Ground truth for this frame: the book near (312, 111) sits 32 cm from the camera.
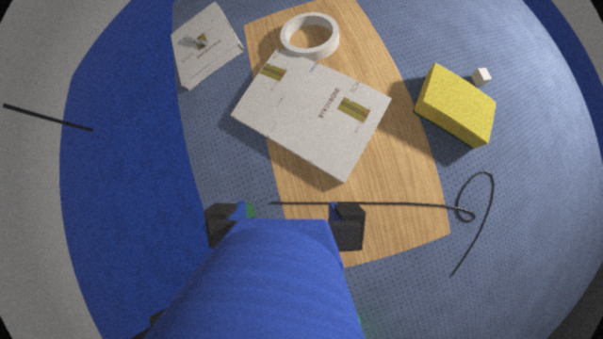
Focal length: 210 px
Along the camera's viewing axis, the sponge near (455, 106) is 25 cm out.
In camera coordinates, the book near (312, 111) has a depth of 32 cm.
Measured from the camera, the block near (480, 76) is 26 cm away.
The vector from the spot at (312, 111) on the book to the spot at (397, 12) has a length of 31 cm.
